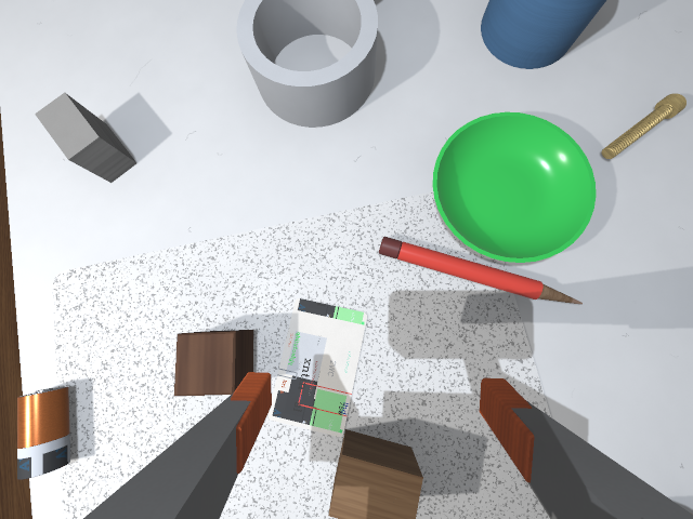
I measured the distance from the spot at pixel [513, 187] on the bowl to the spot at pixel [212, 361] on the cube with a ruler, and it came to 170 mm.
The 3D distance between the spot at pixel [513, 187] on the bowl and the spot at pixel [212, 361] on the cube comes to 170 mm.
